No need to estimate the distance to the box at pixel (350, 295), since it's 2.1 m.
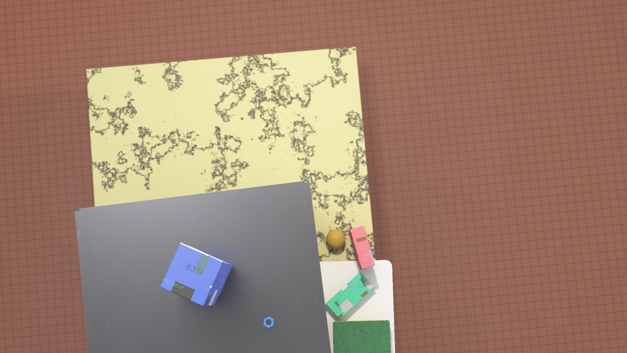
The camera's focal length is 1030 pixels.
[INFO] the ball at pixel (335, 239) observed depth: 2.1 m
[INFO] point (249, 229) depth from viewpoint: 1.7 m
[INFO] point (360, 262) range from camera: 2.1 m
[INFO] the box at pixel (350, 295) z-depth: 2.1 m
